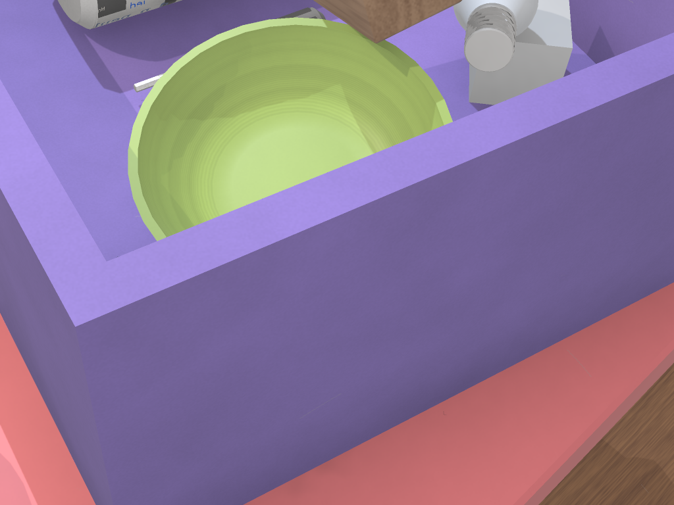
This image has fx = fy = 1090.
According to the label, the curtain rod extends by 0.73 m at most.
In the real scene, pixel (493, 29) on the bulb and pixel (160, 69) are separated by 0.135 m, point to point.
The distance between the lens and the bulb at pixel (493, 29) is 0.351 m.
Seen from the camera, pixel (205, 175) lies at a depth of 0.353 m.
